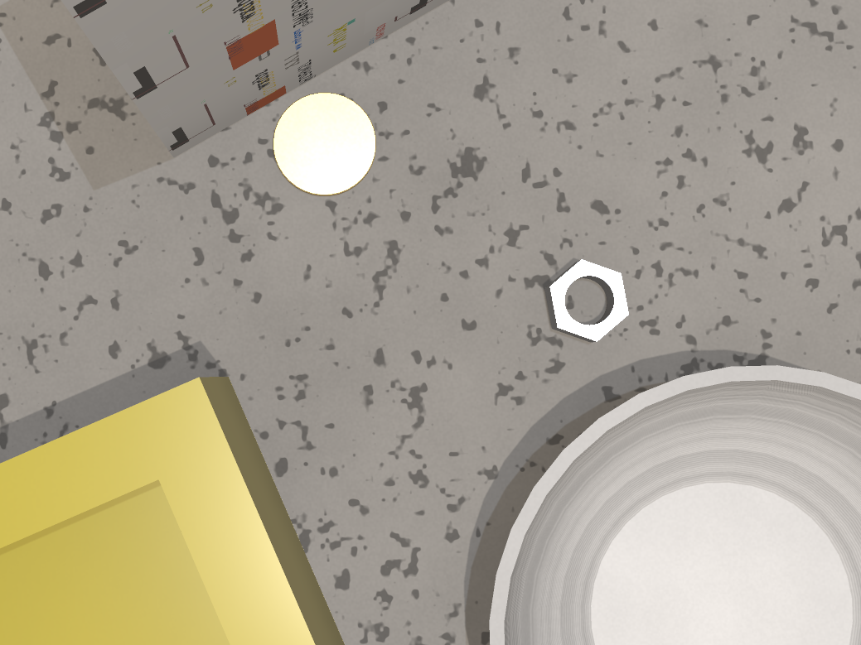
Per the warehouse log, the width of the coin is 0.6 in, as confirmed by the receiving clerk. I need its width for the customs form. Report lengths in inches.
0.6 in wide.
